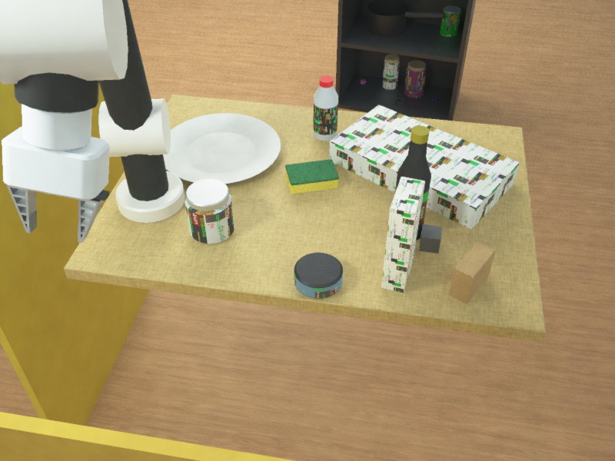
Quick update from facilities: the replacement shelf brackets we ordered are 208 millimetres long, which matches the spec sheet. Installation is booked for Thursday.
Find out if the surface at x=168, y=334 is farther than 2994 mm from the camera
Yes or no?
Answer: no
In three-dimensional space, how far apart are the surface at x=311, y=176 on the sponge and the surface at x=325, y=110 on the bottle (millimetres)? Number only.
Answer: 177
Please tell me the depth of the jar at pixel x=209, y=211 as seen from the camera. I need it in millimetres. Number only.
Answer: 1166
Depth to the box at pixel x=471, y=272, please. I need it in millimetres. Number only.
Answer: 1074
